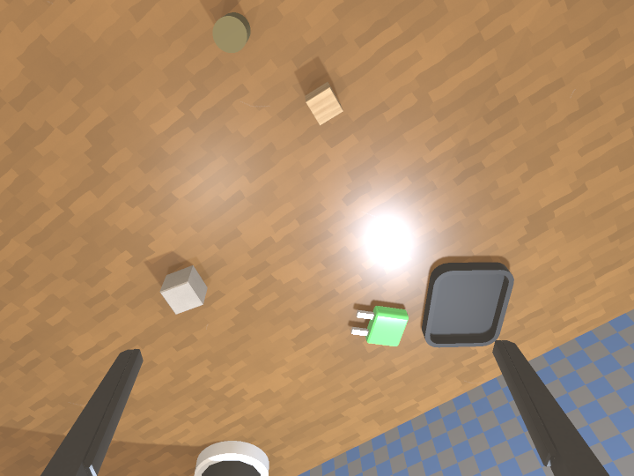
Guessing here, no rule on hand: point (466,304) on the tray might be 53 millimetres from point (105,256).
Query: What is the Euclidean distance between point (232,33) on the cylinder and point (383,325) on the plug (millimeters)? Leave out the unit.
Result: 298
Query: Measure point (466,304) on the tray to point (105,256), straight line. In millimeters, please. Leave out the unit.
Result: 352
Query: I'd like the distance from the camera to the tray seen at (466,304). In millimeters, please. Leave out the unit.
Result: 468
